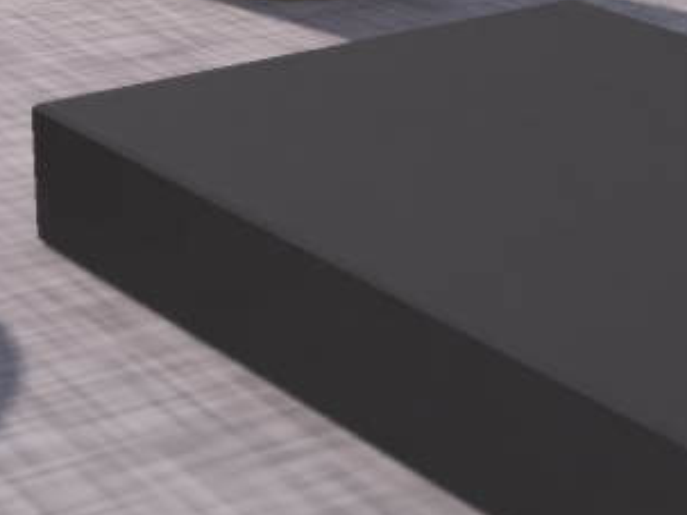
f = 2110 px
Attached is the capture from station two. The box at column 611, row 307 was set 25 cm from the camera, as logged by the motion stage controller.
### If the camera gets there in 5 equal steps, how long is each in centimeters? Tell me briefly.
It works out to 5 cm.

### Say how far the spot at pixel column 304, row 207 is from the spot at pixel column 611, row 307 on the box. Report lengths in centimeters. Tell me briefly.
I get 4.9 cm.

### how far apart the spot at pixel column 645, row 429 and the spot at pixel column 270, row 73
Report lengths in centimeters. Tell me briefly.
13.1 cm

